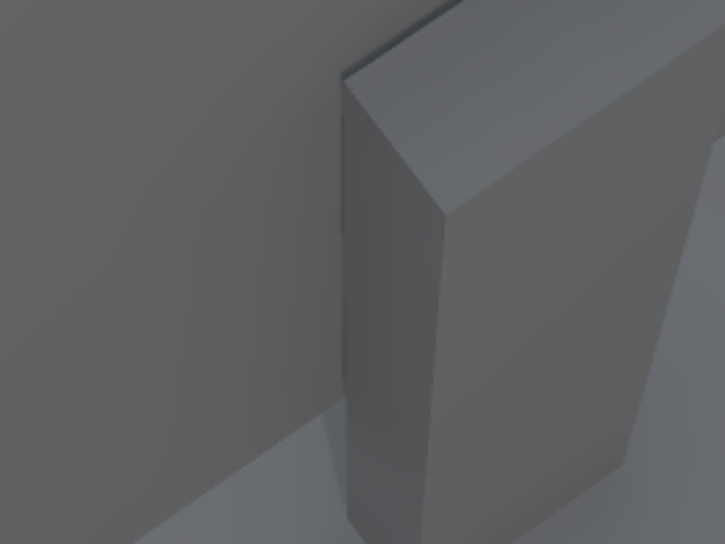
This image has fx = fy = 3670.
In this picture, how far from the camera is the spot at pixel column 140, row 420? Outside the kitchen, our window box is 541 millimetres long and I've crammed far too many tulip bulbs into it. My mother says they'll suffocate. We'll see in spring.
That's 619 millimetres.
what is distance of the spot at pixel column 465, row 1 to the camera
Approximately 531 millimetres.
